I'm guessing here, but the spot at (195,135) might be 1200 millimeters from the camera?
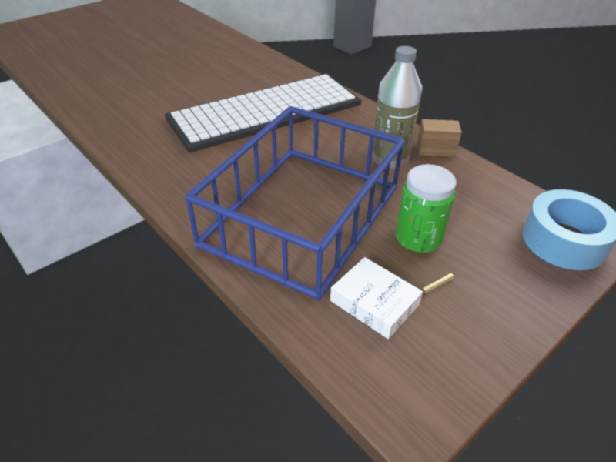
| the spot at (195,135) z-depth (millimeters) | 887 |
